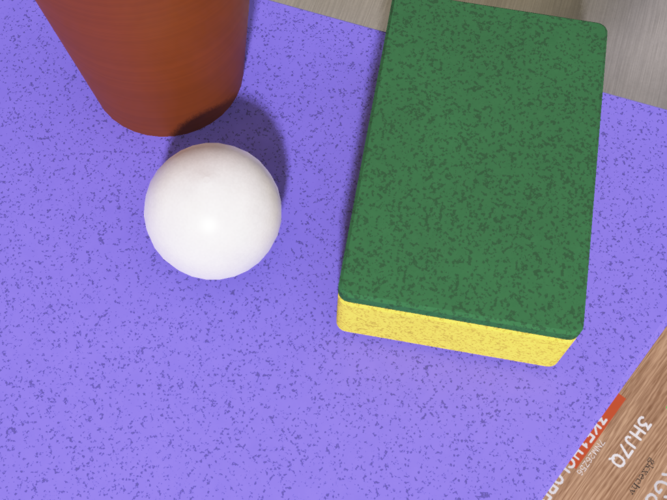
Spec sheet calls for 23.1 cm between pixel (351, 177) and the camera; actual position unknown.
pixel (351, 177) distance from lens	34 cm.
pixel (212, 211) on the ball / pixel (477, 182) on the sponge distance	8.1 cm.
